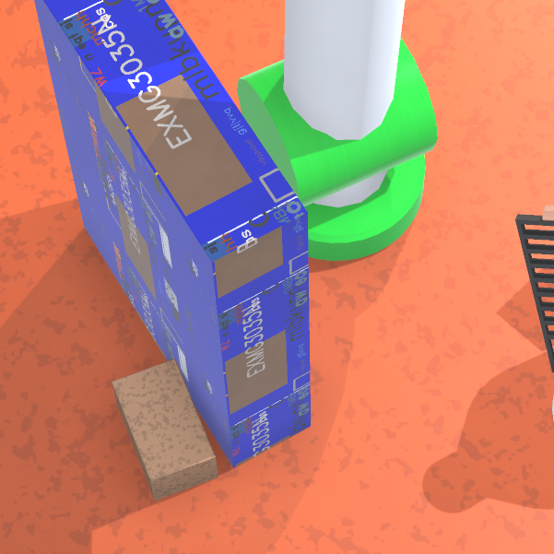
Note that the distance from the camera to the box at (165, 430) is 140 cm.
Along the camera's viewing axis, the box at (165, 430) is 140 cm out.
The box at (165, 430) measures 5 cm across.
